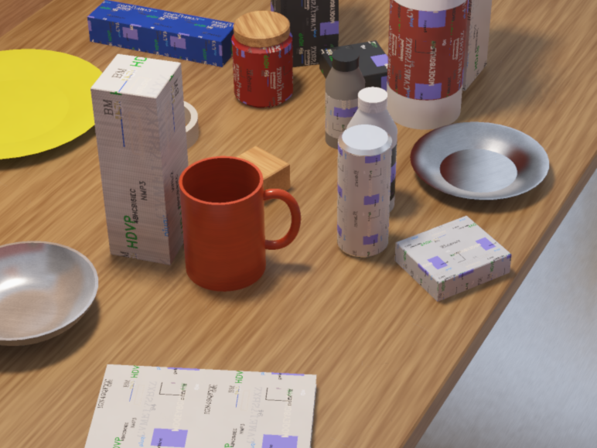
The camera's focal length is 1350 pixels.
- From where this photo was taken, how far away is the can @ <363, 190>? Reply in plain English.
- It's roughly 1.33 metres from the lens.
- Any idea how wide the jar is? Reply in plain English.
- Roughly 0.07 metres.
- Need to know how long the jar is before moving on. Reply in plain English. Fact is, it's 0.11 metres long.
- 0.11 metres.
